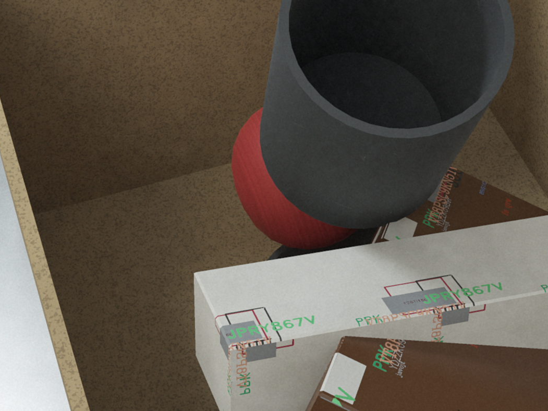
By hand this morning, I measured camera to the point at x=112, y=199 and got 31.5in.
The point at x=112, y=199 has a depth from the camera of 31.5in.
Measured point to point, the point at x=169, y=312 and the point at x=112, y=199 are 4in apart.
